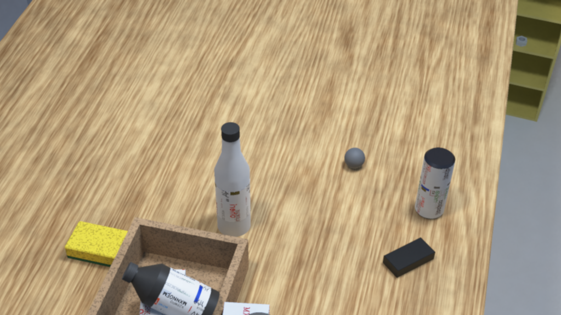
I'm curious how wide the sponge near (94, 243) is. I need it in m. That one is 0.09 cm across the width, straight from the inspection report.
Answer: That 0.09 cm doesn't fit this picture. I'd estimate 0.09 meters.
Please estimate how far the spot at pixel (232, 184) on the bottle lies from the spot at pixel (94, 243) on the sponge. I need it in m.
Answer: 0.26 meters
